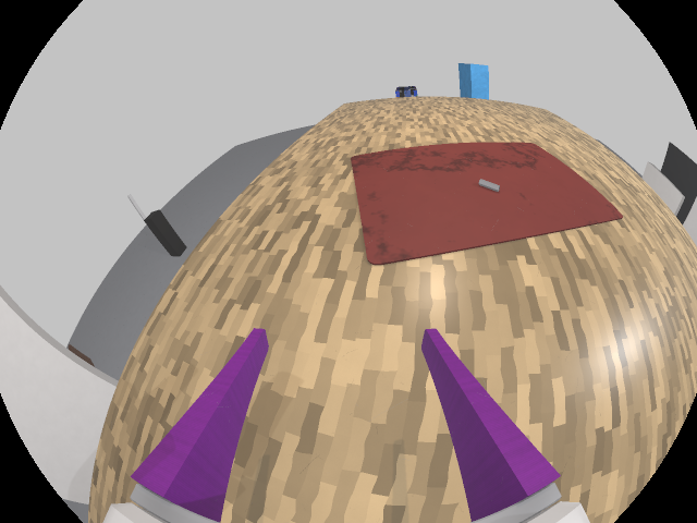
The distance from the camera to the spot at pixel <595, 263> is 15.7 cm.
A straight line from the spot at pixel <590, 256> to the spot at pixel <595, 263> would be 1 cm long.
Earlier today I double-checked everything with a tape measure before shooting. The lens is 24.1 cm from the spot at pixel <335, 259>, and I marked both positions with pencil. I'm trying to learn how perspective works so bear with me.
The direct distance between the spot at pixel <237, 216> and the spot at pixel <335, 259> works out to 22.4 cm.
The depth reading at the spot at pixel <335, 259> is 24.1 cm.
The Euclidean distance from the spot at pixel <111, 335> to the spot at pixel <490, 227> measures 290.5 cm.
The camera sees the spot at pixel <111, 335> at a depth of 137 cm.
